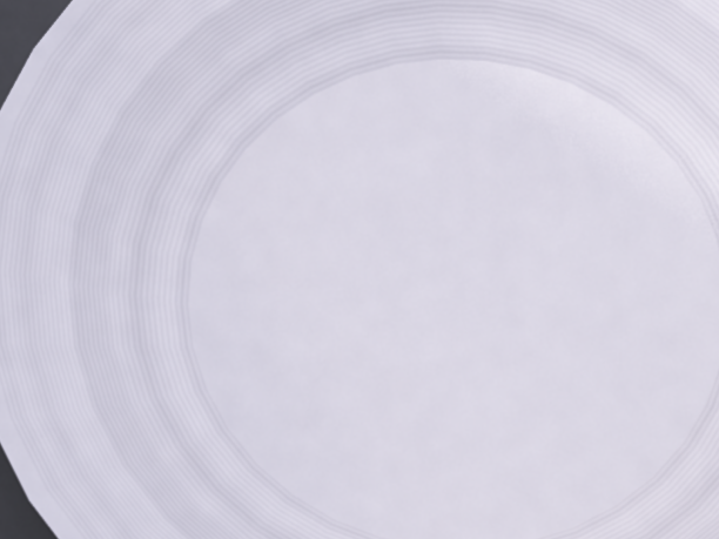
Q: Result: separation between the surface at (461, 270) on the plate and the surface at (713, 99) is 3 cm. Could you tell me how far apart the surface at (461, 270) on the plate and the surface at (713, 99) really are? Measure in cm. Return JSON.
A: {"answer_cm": 3}
